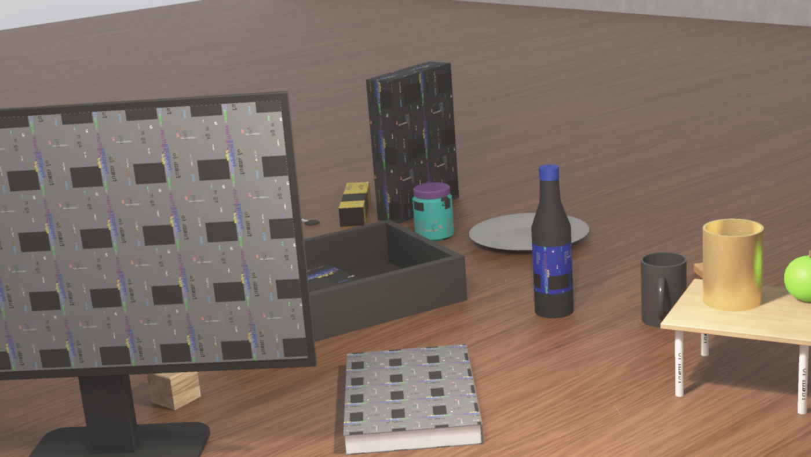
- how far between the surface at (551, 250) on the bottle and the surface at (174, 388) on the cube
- That's roughly 1.9 feet.
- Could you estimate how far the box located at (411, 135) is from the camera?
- Somewhere near 7.6 feet.
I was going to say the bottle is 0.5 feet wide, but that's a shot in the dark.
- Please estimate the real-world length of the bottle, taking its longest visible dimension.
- It comes to about 0.8 feet.
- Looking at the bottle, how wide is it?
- That'd be about 0.2 feet.
